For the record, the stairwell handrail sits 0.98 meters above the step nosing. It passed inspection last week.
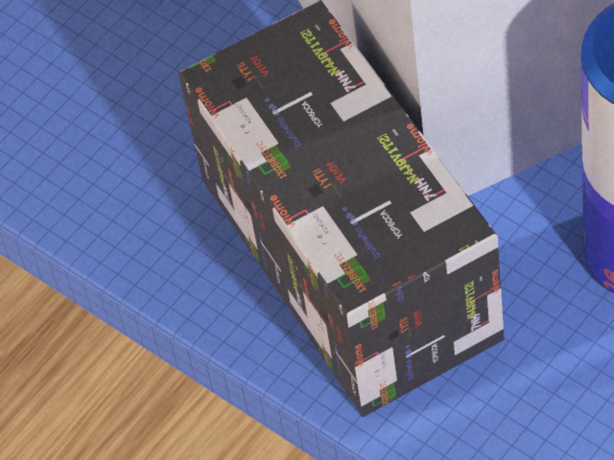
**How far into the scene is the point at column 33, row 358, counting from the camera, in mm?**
2074 millimeters.

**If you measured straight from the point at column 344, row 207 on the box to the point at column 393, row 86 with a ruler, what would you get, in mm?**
73 millimeters.

